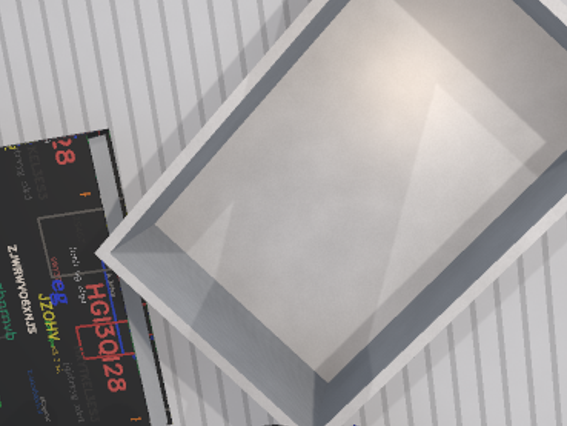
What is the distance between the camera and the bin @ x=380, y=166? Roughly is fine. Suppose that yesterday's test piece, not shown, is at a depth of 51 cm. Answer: 32 cm
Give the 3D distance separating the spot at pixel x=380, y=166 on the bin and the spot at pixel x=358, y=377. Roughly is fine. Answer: 9 cm
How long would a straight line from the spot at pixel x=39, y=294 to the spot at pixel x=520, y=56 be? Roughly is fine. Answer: 24 cm
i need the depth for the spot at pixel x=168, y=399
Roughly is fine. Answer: 37 cm
